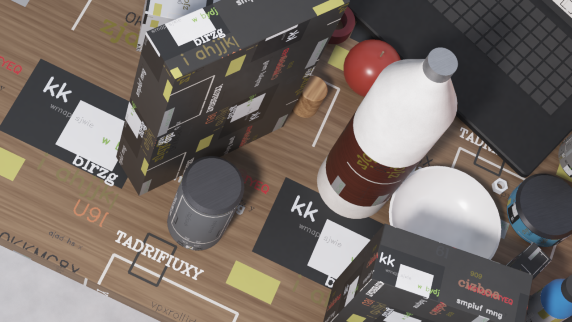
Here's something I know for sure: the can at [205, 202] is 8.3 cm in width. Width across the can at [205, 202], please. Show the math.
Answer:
Real size: about 8.3 cm (given)
No estimate is needed, so the answer is 8.3 cm.
